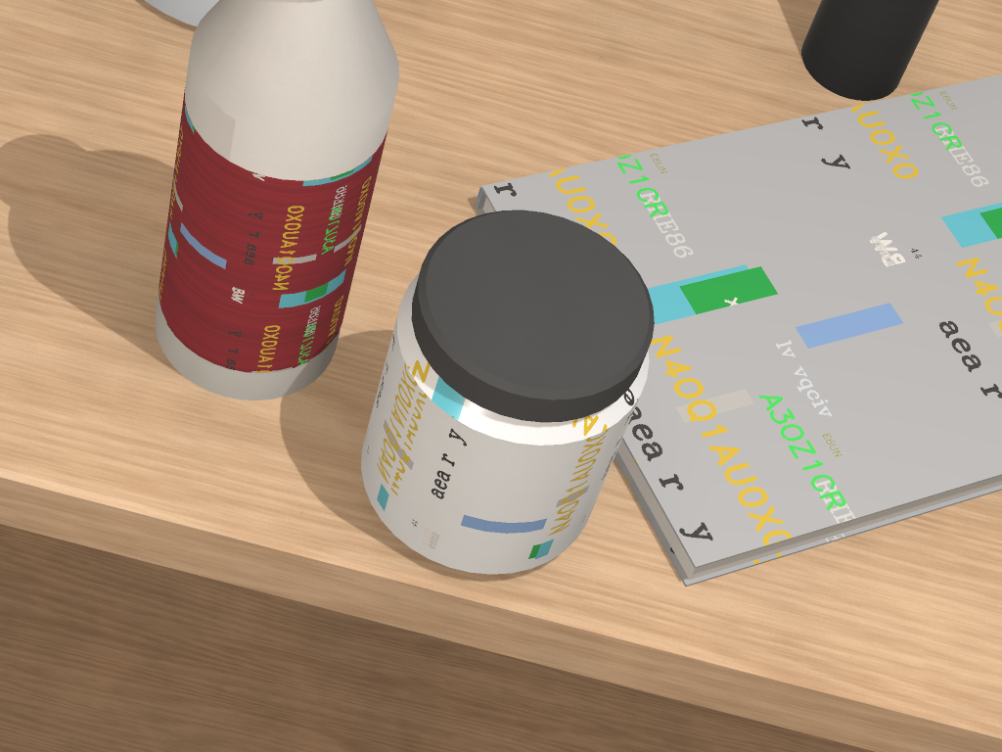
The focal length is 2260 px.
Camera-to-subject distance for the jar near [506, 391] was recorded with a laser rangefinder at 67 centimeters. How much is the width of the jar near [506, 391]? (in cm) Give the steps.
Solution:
Depth: about 67.0 cm (as stated)
Opposite edges: (389, 345), (621, 438)
Size in pixels = sqrt((621 - 389)^2 + (438 - 345)^2) = 250 px
Actual size = depth * size in pixels / focal length = 67.0 * 250 / 2260 = 7.4 cm
